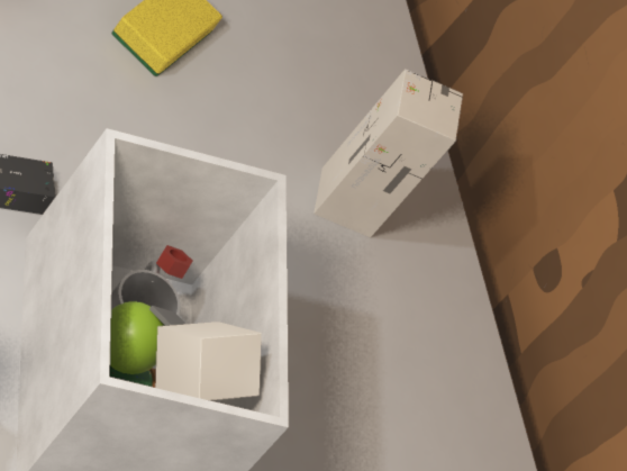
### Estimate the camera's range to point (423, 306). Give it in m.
3.9 m

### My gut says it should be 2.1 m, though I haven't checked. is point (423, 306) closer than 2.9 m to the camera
no

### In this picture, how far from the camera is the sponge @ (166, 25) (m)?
3.9 m

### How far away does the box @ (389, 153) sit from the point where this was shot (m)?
3.8 m

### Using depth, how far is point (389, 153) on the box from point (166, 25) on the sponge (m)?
0.3 m

